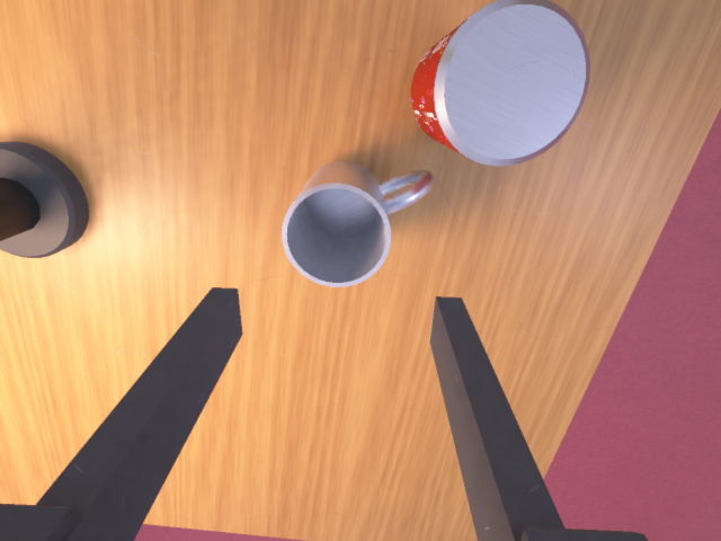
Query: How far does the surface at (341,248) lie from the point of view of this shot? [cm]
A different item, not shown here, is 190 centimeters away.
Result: 30.4 centimeters
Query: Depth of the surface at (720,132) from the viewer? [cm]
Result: 103.4 centimeters
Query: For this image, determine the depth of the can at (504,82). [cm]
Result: 18.4 centimeters
